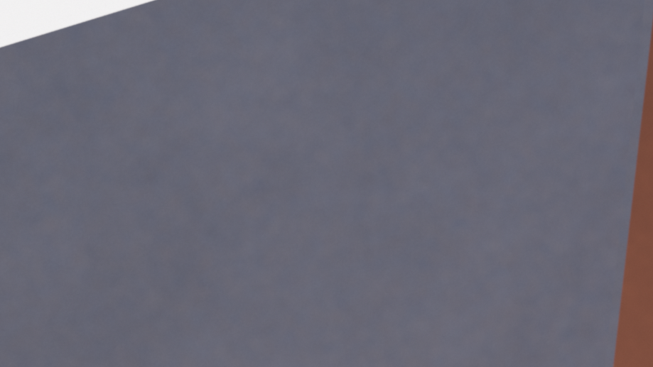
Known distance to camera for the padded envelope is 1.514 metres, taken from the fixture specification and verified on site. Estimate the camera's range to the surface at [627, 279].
2.506 metres
